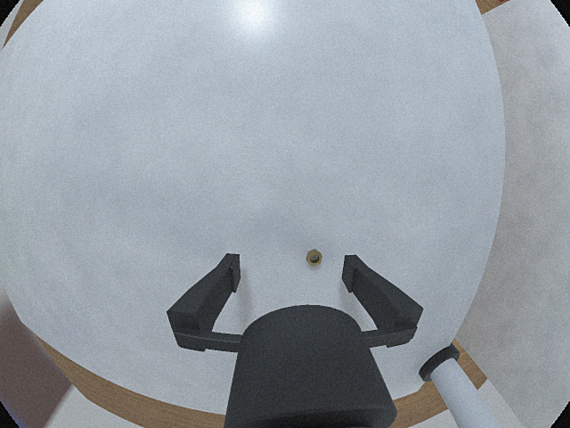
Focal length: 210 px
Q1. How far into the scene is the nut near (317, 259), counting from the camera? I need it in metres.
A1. 0.191 m

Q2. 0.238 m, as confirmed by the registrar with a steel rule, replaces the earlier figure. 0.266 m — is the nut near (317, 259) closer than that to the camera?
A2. Yep

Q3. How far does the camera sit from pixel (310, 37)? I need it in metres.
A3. 0.179 m

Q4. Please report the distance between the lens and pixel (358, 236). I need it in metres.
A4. 0.237 m

